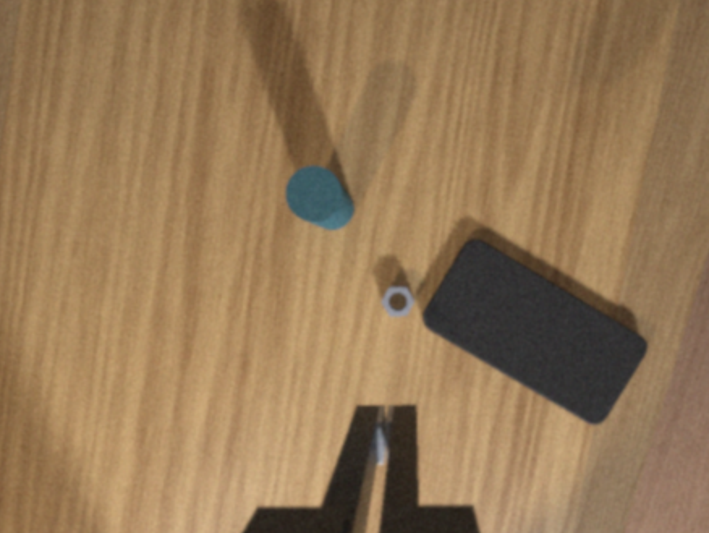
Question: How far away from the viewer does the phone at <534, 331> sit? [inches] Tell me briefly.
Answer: That's 10 in.

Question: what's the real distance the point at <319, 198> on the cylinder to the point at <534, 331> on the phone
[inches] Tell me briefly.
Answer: About 6.4 in, straight-line.

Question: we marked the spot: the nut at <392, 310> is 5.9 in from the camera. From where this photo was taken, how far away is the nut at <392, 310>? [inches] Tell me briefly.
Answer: The camera is 5.9 in from the nut at <392, 310>.

